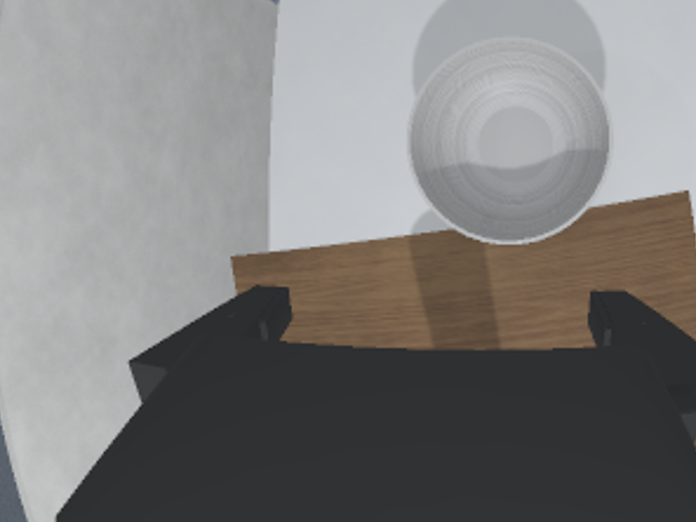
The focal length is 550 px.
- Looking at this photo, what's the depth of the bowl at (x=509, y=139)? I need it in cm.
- 41.4 centimetres
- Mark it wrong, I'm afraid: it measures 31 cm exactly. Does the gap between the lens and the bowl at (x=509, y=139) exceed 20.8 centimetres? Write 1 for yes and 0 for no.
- 1
